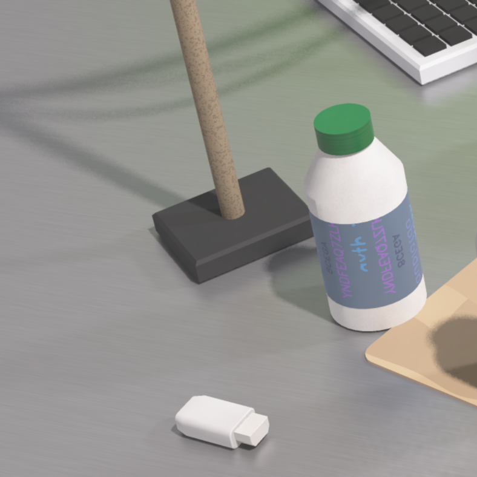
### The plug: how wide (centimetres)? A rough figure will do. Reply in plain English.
The physical width of the plug comes out to 2 centimeters.

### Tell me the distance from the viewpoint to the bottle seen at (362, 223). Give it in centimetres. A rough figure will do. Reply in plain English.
The range from the camera to the bottle seen at (362, 223) is 115 centimeters.

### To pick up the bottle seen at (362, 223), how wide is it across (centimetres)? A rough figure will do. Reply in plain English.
The physical width of the bottle seen at (362, 223) comes out to 5 centimeters.

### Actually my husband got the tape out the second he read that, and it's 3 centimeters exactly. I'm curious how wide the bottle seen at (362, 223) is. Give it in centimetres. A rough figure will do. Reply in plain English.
The width across the bottle seen at (362, 223) works out to 3 centimeters.

